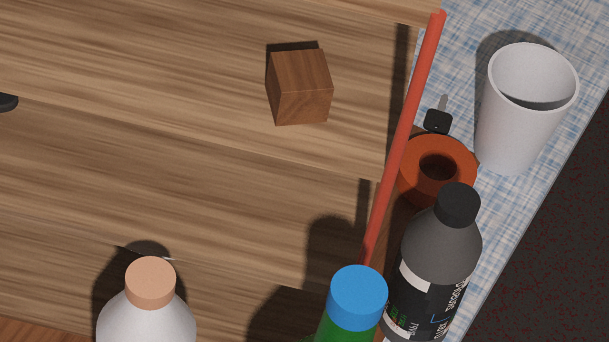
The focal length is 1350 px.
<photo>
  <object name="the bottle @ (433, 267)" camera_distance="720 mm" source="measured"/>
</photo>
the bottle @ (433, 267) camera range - 720 mm
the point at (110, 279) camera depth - 779 mm
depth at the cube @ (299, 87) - 587 mm
